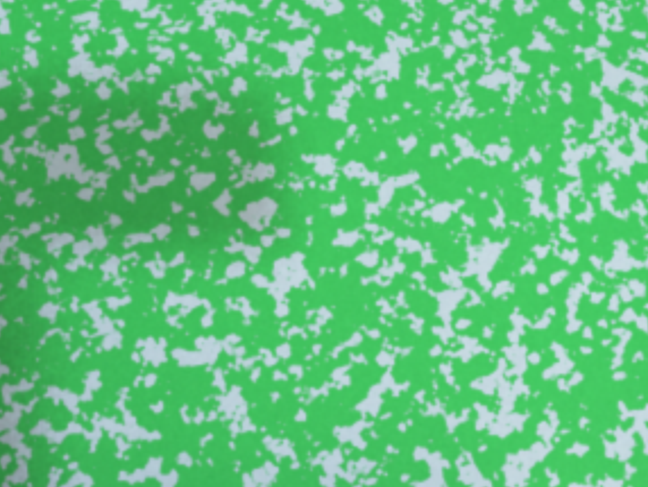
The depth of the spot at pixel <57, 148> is 14.3 cm.
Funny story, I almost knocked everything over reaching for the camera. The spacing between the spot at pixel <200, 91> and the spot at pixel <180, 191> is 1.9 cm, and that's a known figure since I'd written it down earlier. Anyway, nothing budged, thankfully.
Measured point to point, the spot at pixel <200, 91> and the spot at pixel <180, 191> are 1.9 cm apart.
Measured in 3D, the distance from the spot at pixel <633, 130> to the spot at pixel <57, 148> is 10.4 cm.
